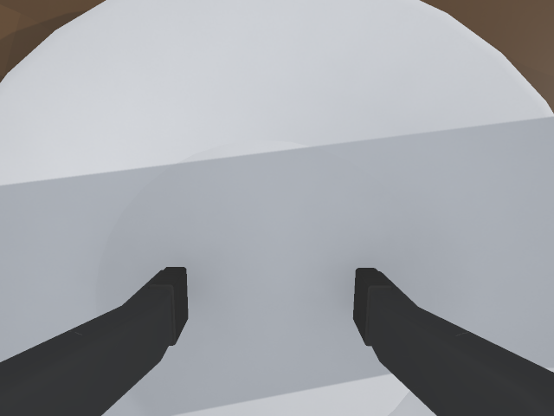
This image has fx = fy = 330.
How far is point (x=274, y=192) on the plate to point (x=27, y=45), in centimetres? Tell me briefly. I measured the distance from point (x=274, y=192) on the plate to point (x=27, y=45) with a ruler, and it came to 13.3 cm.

The segment joining point (x=274, y=192) on the plate and point (x=27, y=45) has a length of 13.3 cm.

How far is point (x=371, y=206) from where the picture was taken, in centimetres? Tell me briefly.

The camera is separated from point (x=371, y=206) by 15.9 cm.

